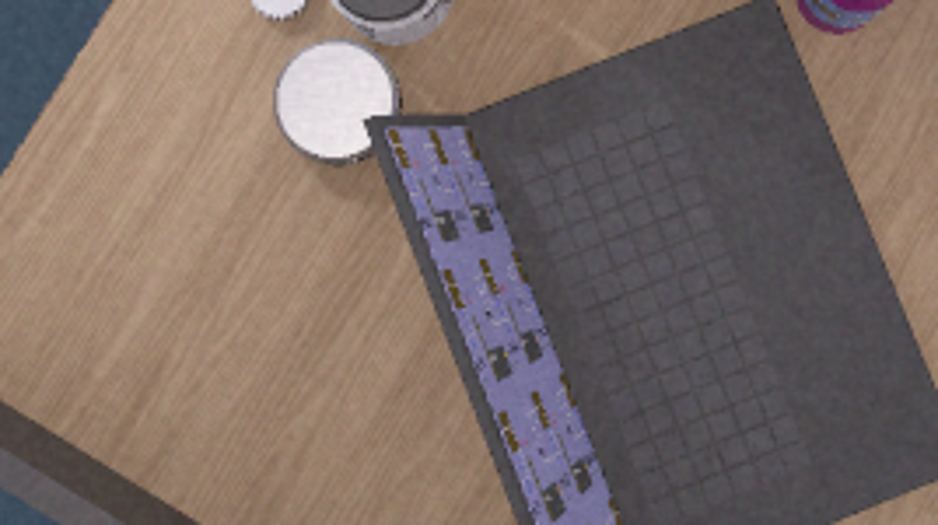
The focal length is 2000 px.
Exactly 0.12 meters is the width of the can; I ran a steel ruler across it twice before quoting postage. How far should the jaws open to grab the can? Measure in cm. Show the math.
Physical size = 12.0 cm, as given
No estimate is needed, so the answer is 12.0 cm.
